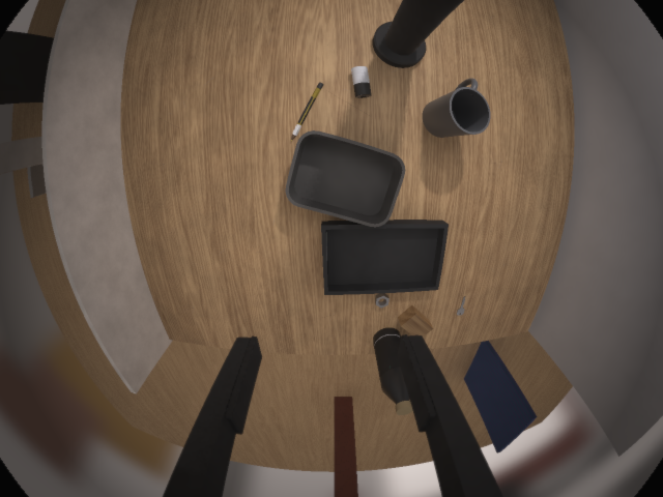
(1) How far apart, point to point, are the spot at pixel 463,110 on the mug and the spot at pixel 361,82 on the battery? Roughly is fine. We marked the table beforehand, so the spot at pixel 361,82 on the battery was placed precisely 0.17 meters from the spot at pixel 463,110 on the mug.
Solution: 0.17 meters
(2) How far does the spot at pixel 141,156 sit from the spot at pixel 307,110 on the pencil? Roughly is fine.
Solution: about 0.35 meters
